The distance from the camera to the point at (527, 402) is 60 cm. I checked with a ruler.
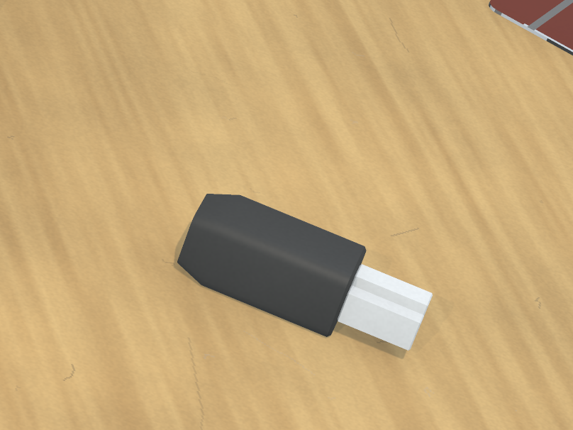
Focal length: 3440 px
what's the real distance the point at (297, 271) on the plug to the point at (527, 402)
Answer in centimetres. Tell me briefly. I get 4.7 centimetres.
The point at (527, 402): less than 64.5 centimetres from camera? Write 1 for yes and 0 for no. 1
